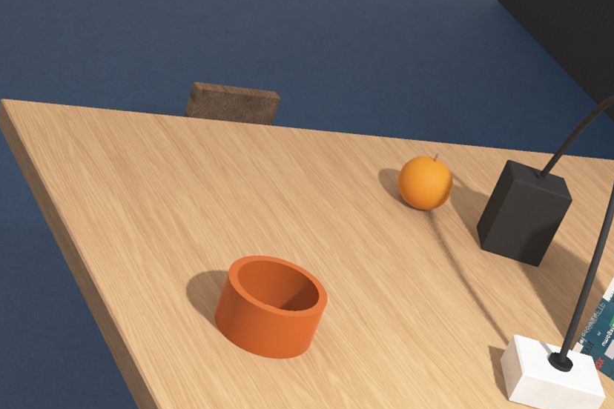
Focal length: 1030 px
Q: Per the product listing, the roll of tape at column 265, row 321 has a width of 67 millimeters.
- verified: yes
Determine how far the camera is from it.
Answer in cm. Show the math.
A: Physical size ≈ 6.7 cm (your figure)
Opposite edges: (222, 291), (318, 323)
Size in the image = √((318 − 222)² + (323 − 291)²) = 101 px
Depth = focal length × physical size ÷ size in the image = 1030 × 6.7 ÷ 101 = 68.3 cm
